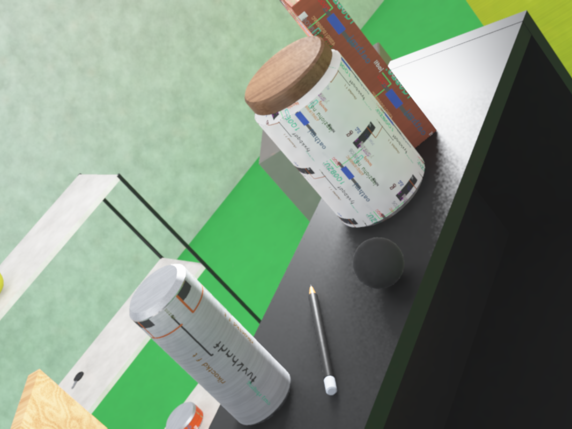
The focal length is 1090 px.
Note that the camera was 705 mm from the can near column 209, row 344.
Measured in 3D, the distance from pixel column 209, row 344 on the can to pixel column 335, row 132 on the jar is 184 mm.
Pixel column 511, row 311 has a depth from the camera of 1026 mm.
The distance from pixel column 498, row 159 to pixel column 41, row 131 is 2864 mm.
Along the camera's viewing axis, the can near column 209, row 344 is 705 mm out.
